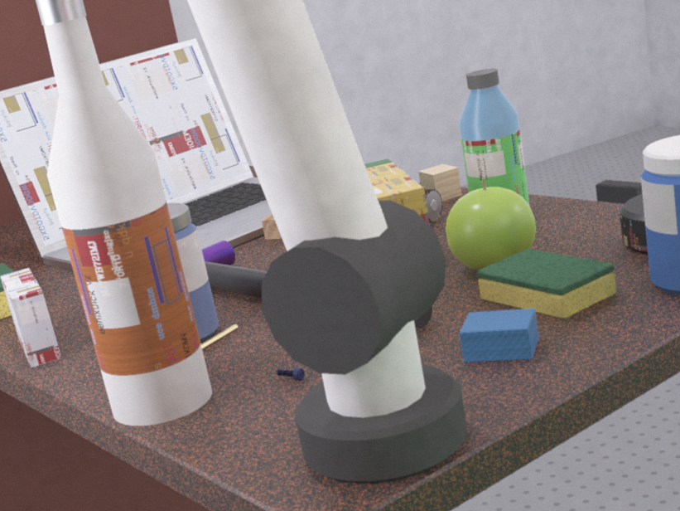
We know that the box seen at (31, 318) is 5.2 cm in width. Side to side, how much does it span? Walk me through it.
Actual span = 5.2 cm (as stated)
No estimate is needed, so the answer is 5.2 cm.
